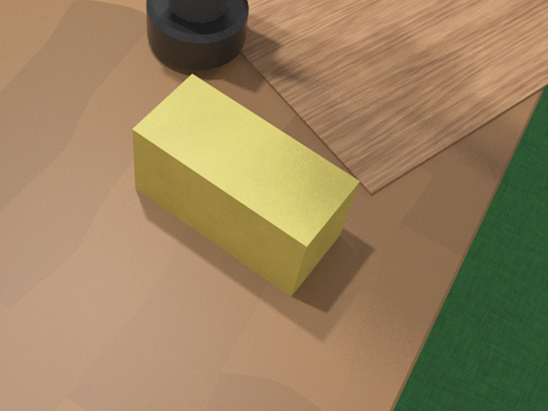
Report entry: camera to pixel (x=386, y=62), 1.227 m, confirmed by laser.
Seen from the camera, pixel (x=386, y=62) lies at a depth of 1.227 m.
